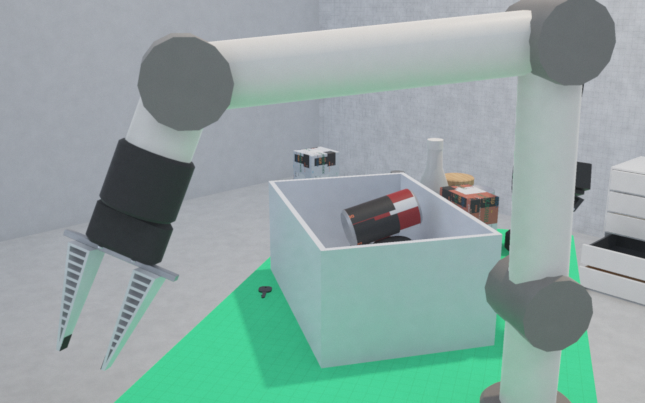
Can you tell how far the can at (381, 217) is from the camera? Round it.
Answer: About 43 in.
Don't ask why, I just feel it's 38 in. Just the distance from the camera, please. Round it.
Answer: About 43 in.
